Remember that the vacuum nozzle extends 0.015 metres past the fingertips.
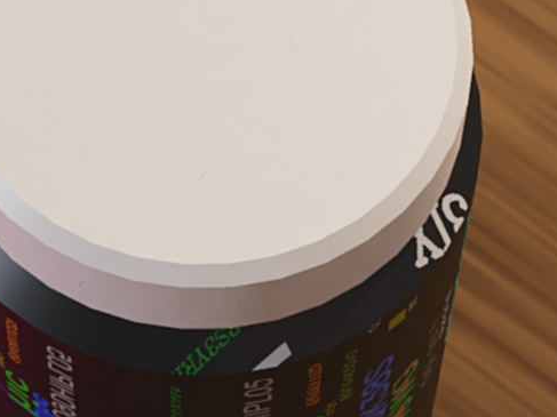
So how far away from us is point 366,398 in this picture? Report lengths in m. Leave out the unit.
0.38
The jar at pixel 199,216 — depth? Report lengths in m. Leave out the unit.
0.343
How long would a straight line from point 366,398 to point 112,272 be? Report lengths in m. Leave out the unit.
0.052
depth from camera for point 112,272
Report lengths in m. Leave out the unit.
0.342
